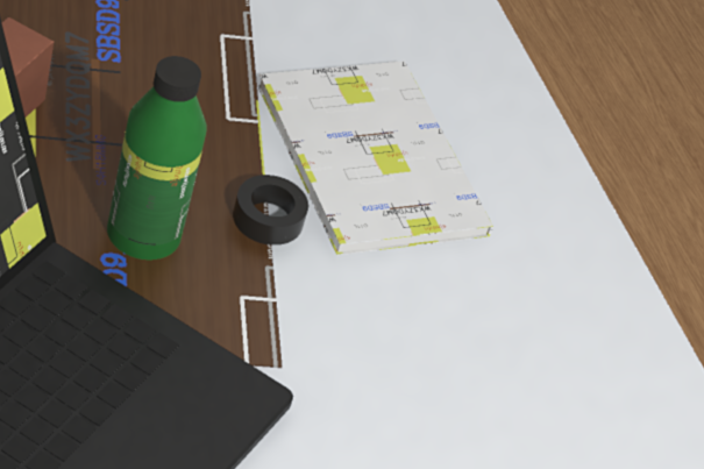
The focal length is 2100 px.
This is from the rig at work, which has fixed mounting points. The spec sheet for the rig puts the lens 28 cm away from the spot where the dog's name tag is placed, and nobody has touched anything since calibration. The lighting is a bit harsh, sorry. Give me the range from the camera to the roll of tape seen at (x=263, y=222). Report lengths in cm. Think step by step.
True span ~ 5.0 cm
Edges: (236, 201), (305, 219)
Span in pixels = sqrt((305 - 236)**2 + (219 - 201)**2) = 71 px
Distance = focal length * true span / span in pixels = 2100 * 5.0 / 71 = 147.9 cm
